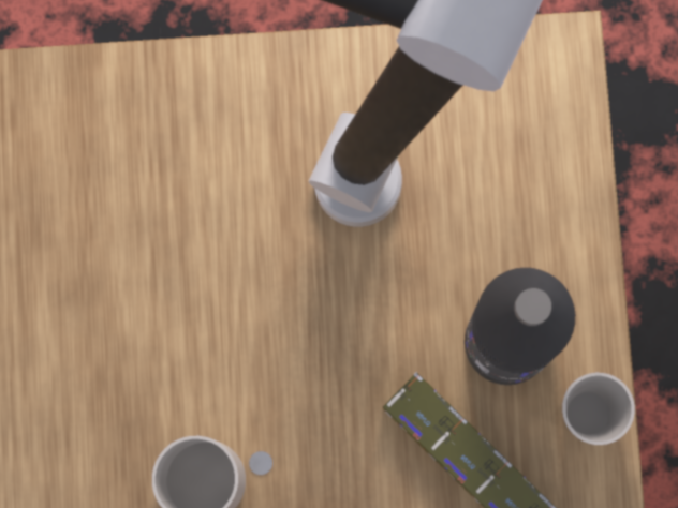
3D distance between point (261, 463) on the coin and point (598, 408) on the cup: 344 millimeters
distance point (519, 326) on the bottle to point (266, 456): 379 millimeters
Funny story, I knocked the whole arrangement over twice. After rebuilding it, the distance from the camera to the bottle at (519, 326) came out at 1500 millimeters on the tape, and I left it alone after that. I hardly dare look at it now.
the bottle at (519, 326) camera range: 1500 millimeters
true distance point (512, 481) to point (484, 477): 28 millimeters
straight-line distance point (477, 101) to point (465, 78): 777 millimeters
